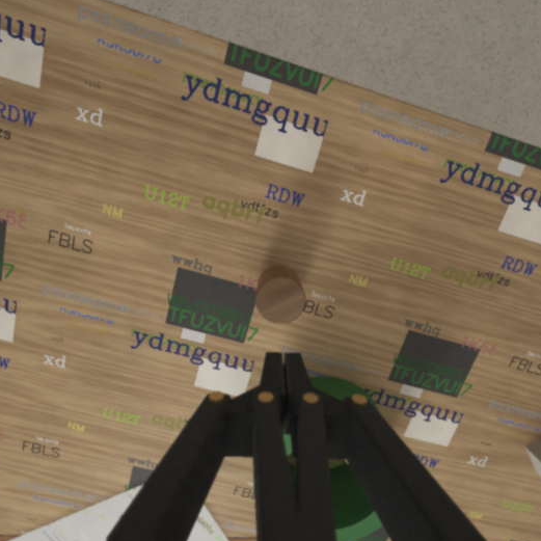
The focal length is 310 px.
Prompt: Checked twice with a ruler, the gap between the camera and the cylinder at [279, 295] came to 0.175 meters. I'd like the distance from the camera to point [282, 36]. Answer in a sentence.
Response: The camera sees point [282, 36] at a depth of 0.73 meters.

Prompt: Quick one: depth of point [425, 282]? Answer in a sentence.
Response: The distance between the lens and point [425, 282] is 0.205 meters.

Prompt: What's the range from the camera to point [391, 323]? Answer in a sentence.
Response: In camera coordinates, point [391, 323] has a depth of 0.212 meters.

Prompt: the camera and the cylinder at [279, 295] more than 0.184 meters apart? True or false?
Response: false

